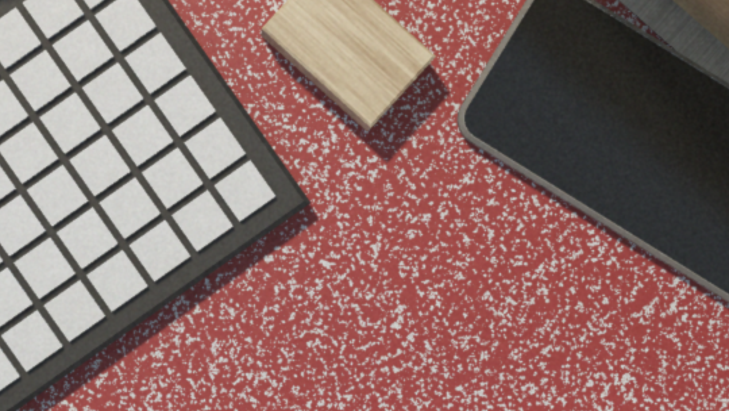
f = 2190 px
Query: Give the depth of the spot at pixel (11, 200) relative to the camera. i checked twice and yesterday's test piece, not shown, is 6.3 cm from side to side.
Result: About 79.7 cm
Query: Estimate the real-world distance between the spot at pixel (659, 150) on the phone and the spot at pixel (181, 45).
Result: About 18 cm
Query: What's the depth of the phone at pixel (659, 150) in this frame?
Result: About 81.6 cm
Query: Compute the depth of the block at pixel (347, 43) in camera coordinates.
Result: About 79.4 cm
